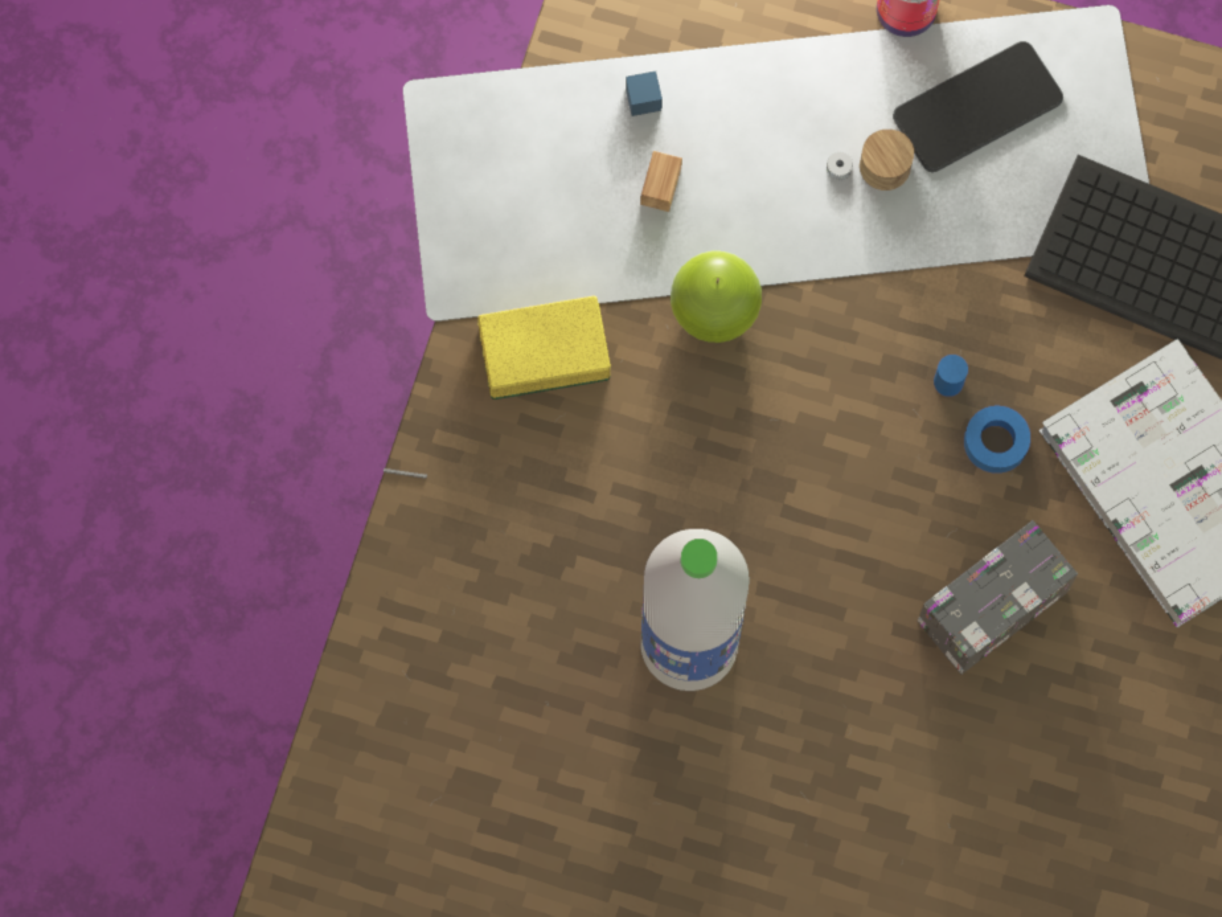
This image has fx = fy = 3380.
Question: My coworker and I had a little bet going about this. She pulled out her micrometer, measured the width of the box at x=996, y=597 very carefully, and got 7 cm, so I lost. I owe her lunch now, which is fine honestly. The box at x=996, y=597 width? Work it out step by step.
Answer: Actual span ≈ 7.0 cm (given)
No estimate is needed, so the answer is 7.0 cm.
